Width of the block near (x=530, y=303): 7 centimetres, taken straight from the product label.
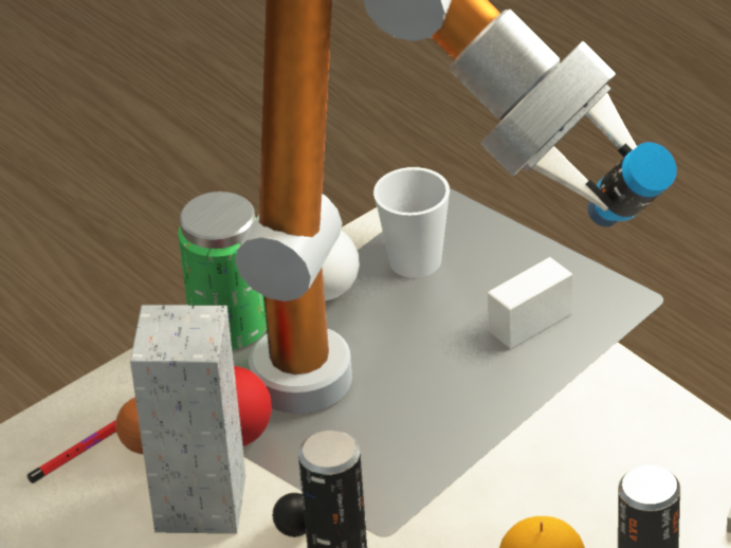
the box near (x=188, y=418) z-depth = 293 centimetres
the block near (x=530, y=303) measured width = 7 centimetres
